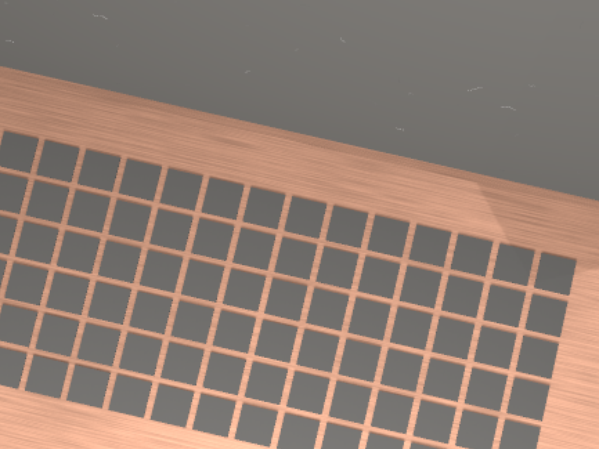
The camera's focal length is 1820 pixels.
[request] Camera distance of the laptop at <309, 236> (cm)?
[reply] approx. 81.4 cm
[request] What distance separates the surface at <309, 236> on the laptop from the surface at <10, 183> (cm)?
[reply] approx. 13.6 cm
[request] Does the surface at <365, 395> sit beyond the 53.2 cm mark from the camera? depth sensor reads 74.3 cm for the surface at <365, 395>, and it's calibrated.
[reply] yes
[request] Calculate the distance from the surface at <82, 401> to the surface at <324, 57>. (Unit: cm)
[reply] approx. 17.5 cm
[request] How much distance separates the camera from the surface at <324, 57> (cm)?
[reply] approx. 69.8 cm
